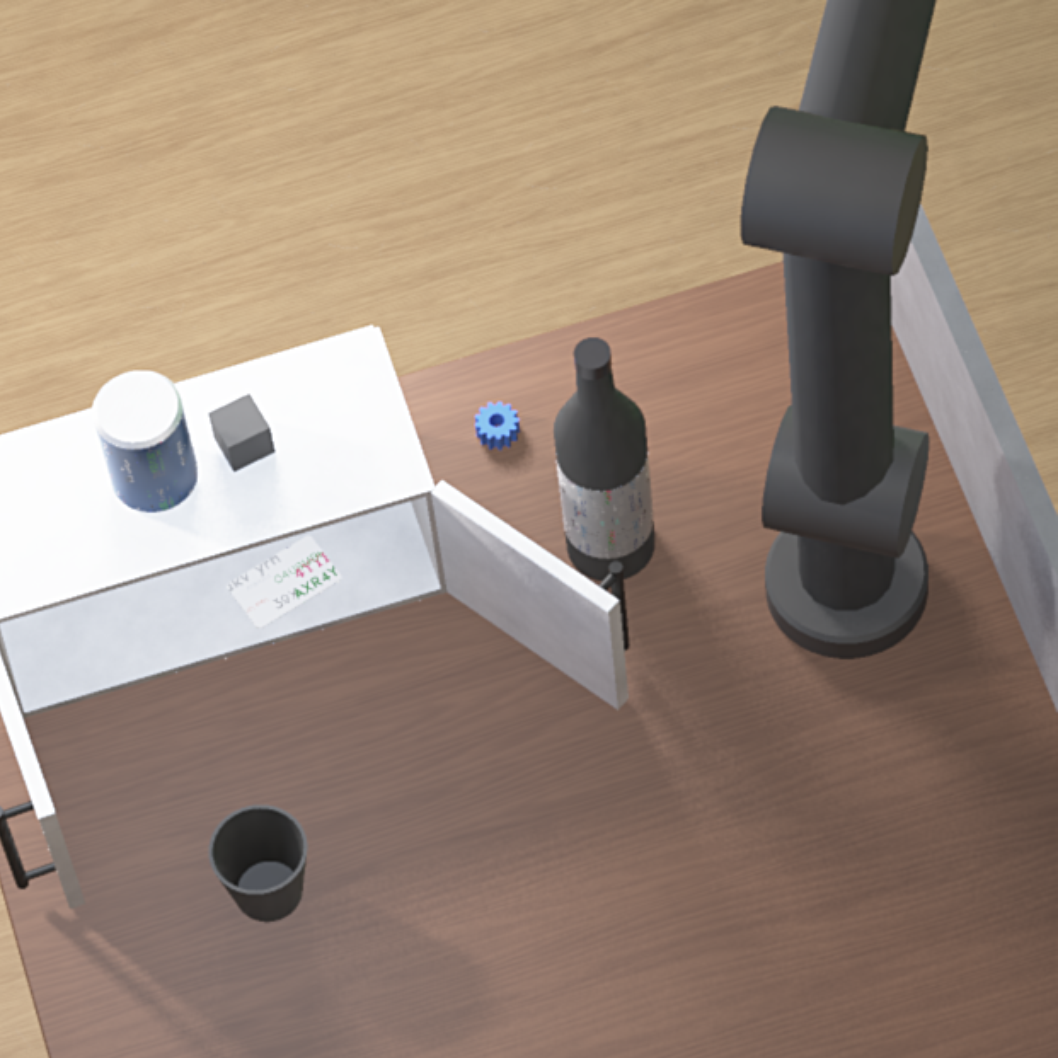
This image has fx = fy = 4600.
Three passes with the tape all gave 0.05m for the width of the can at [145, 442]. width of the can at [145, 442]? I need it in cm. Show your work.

True size = 5.0 cm (as stated)
There's nothing to calculate: the width is 5.0 cm.
